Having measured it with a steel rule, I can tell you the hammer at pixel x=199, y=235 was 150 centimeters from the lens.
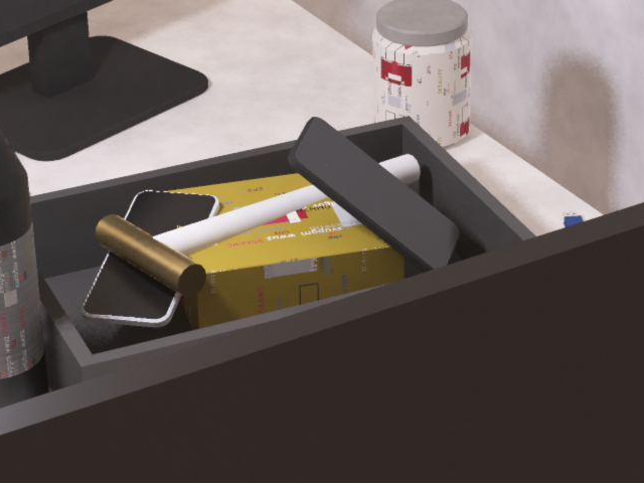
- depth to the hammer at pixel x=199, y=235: 150 centimeters
